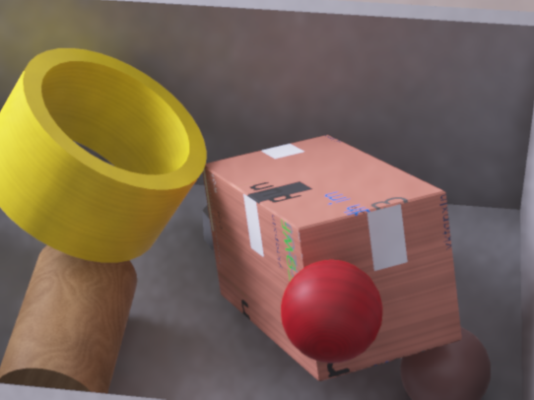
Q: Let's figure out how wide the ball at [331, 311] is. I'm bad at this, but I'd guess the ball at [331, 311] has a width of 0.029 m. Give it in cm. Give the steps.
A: Distance ≈ 55.4 cm
Edge pixels: (281, 311), (381, 311)
Apparent span = 381 - 281 = 100 px
Focal length ≈ 1440 px
Real span = distance * apparent span / focal length = 55.4 * 100 / 1440 = 3.8 cm
